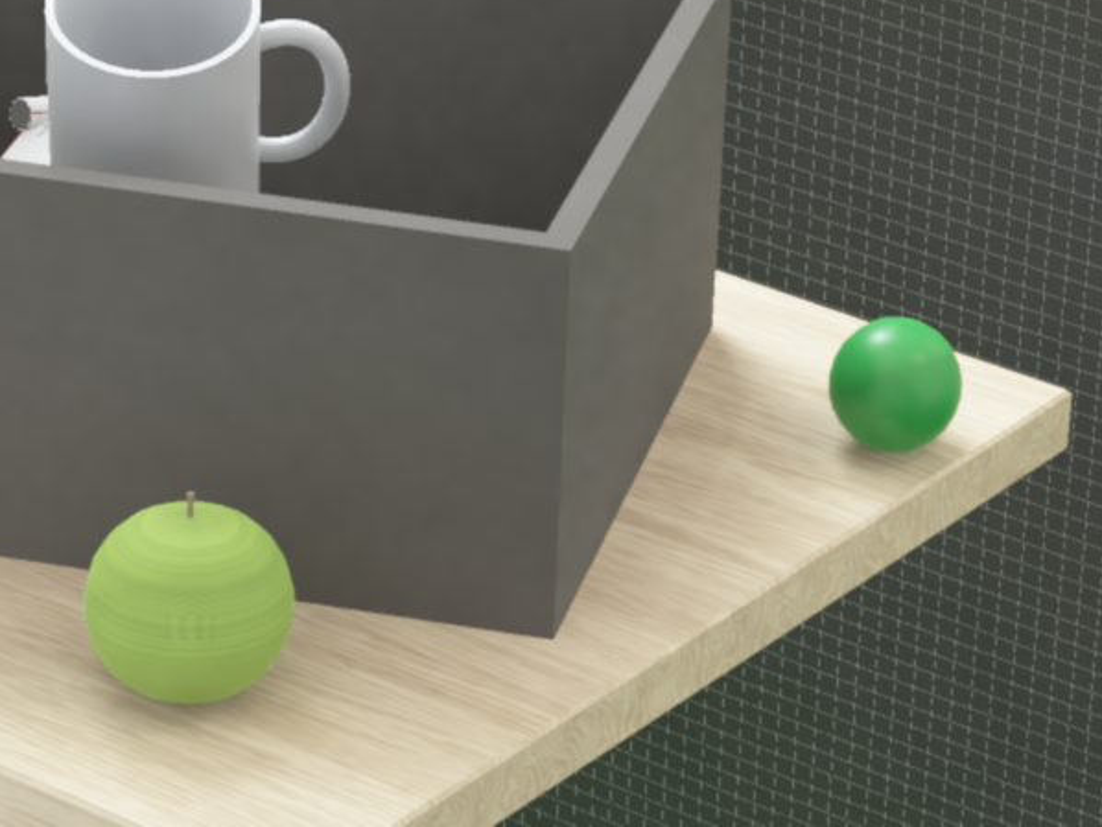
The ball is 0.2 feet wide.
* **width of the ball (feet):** 0.2
